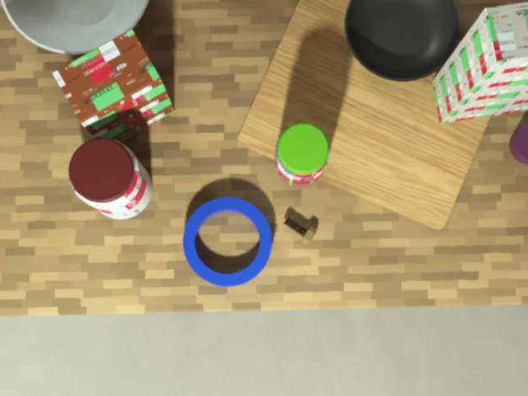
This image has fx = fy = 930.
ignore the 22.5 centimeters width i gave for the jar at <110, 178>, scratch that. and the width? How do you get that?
Depth ≈ 97.0 cm
Opposite edges: (86, 202), (134, 155)
Size in pixels = √((134 − 86)² + (202 − 155)²) = 67 px
Real size = depth × size in pixels / focal length = 97.0 × 67 / 930 = 7.0 cm
